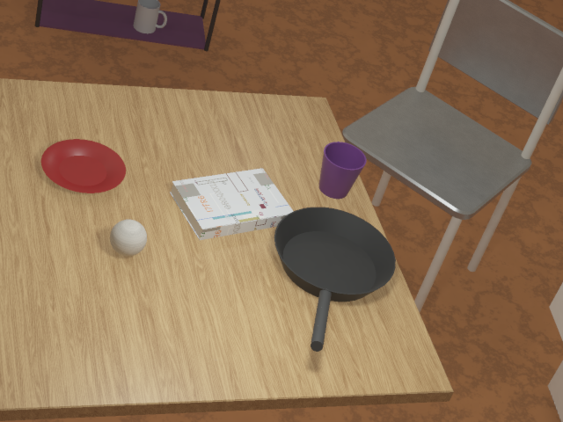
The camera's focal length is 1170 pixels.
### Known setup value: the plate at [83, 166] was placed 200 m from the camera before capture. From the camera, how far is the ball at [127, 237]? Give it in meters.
2.09 m

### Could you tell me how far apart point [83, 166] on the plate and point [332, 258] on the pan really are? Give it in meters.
0.52 m

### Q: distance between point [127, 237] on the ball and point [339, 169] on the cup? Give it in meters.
0.49 m

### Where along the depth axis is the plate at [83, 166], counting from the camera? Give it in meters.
About 2.29 m, going by the photo. Is 200 m a typo?

